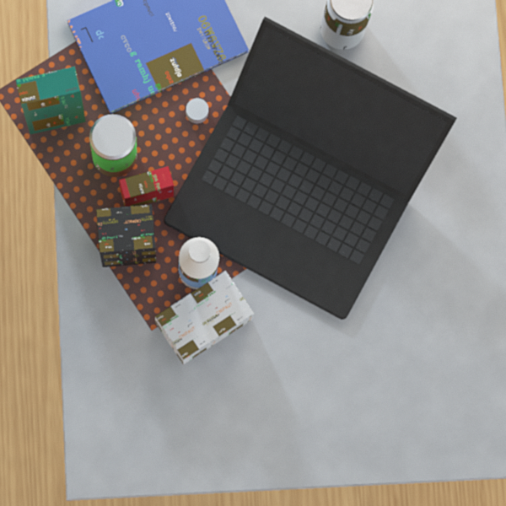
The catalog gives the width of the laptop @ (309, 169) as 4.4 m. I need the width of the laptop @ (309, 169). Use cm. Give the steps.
4.4 m can't be right, so I'll go by the picture.
Depth: about 266.0 cm
Endpoints: (217, 122), (399, 218)
Apparent size = sqrt((399 - 217)^2 + (218 - 122)^2) = 206 px
Focal length: about 1800 px
Actual size = depth * apparent size / focal length = 266.0 * 206 / 1800 = 30.4 cm
